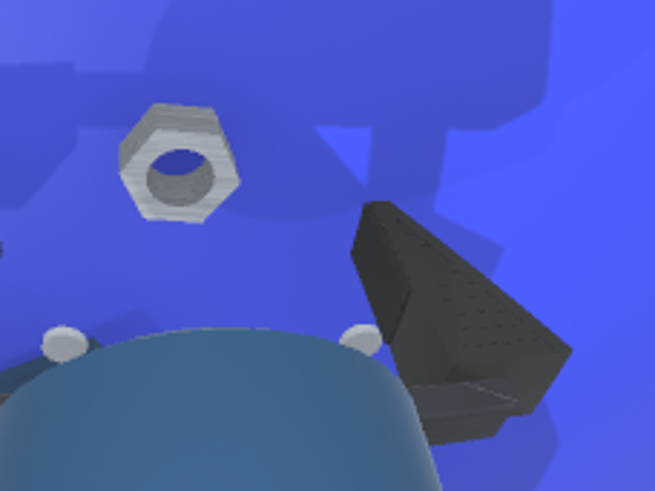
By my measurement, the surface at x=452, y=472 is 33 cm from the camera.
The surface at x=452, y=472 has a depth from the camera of 33 cm.
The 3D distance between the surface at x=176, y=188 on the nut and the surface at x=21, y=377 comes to 9.4 cm.
